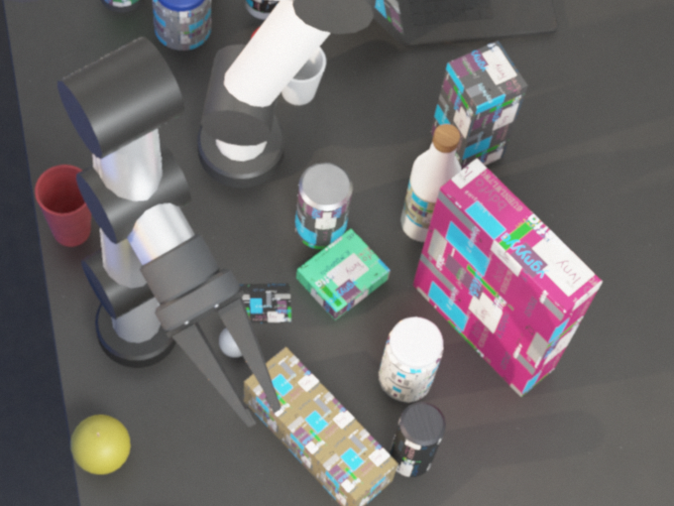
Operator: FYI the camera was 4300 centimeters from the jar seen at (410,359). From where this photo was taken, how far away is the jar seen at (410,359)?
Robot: I think there's been a mix-up: it looks like 186 centimeters, not 4300 centimeters.
